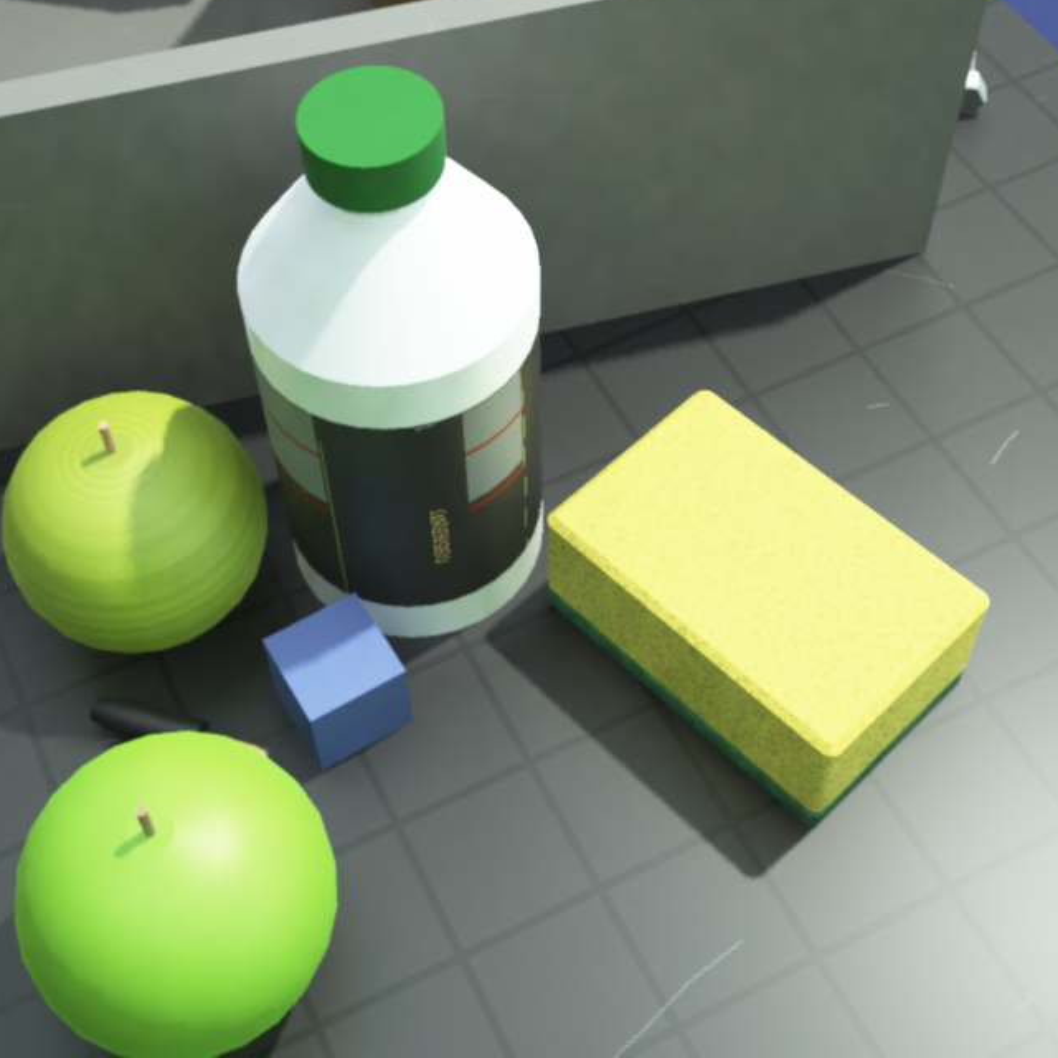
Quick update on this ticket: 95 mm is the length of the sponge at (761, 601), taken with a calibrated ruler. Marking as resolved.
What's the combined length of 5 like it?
475 mm

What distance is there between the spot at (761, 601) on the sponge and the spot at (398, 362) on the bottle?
109 mm

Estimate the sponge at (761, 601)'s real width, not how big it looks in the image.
68 mm

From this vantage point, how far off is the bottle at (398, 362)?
364 mm

